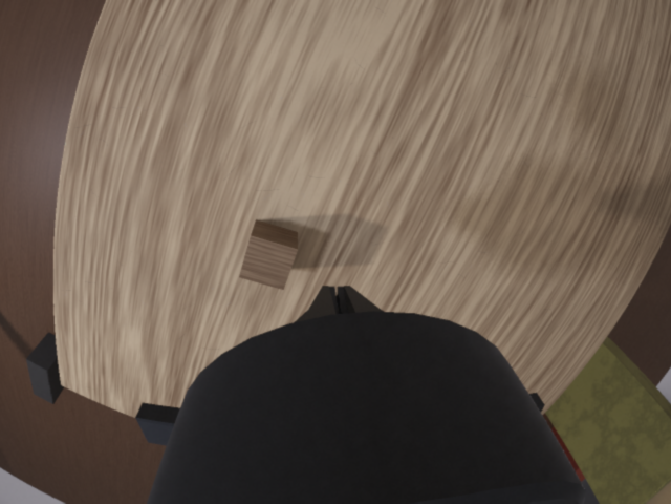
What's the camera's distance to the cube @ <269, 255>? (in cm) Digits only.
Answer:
21.1
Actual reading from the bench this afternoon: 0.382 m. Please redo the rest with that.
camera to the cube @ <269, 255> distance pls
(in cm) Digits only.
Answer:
38.2
